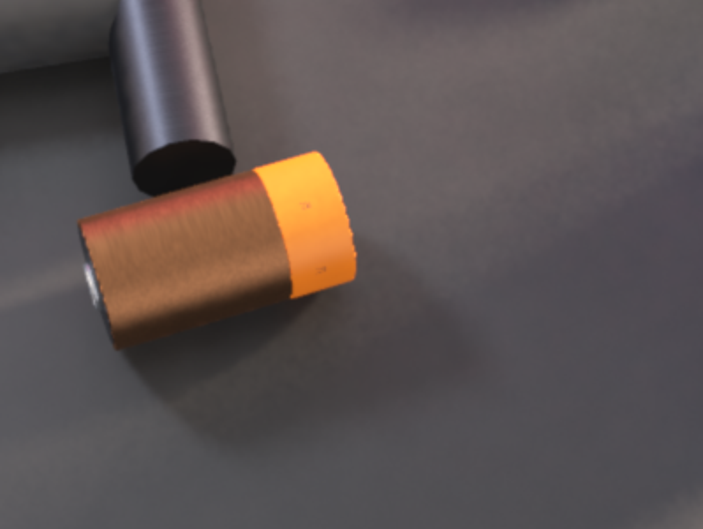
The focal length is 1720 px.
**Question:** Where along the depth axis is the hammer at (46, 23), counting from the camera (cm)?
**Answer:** Approx. 44.6 cm

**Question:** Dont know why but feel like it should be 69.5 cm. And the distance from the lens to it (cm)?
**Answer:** Approx. 44.6 cm

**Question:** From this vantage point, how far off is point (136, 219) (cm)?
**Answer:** Approx. 40.4 cm

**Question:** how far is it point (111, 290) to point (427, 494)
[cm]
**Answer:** Approx. 8.8 cm

